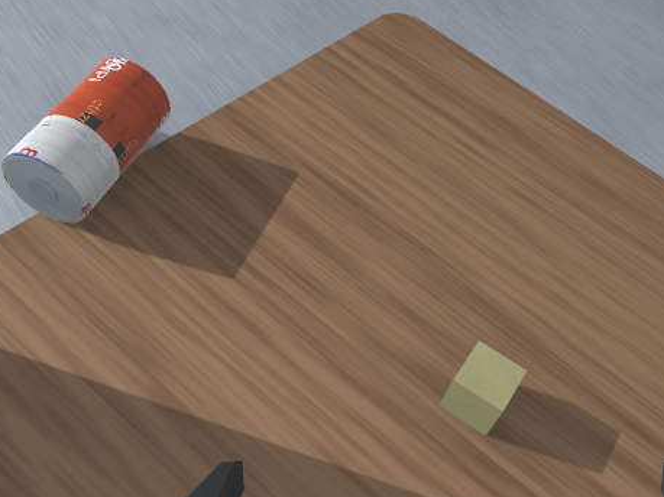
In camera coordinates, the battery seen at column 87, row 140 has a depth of 27 cm.
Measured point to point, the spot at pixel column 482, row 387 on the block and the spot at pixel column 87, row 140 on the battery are 16.5 cm apart.
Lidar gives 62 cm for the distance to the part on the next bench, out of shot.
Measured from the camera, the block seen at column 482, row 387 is 24 cm away.
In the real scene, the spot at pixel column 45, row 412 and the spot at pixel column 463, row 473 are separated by 13.8 cm, point to point.
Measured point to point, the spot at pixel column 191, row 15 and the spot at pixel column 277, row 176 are 11.7 cm apart.
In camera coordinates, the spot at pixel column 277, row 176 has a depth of 31.4 cm.
